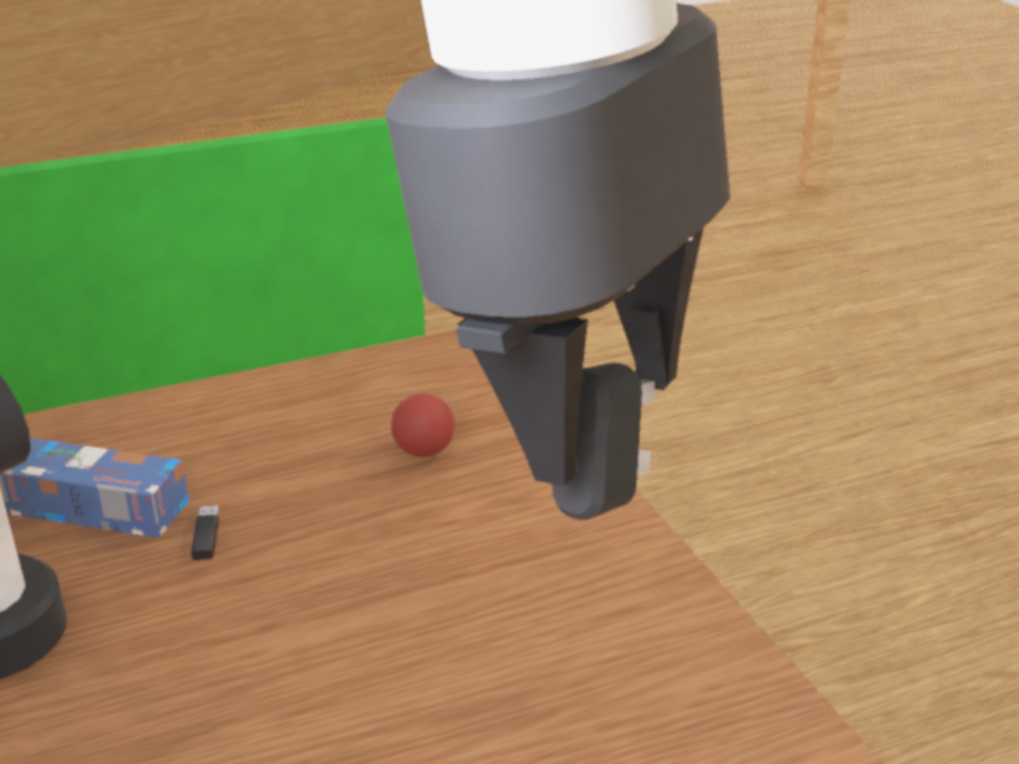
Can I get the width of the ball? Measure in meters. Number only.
0.045
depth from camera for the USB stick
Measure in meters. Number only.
0.868
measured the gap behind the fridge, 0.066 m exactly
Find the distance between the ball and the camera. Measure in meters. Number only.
0.934
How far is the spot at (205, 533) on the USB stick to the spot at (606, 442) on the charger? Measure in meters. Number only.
0.56
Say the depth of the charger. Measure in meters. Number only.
0.371
